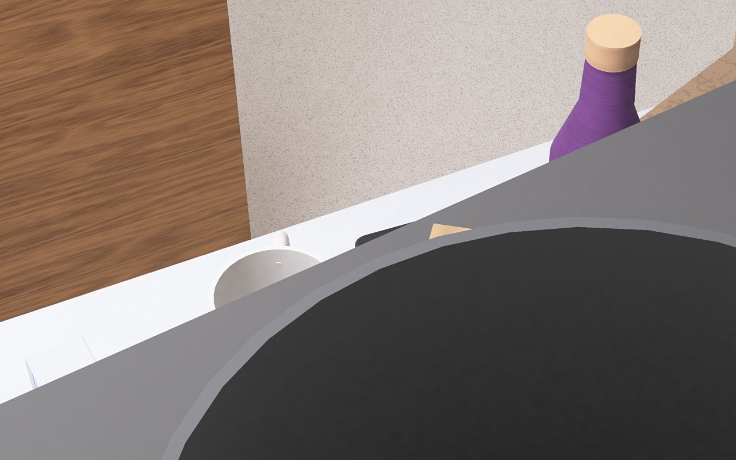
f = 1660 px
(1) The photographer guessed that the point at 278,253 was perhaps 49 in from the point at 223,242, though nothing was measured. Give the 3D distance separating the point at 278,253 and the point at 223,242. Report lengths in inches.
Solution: It's about 35.8 in.
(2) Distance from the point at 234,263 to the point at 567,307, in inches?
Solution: Approximately 25.7 in.
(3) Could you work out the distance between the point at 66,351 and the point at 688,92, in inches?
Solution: Straight line: 17 in.
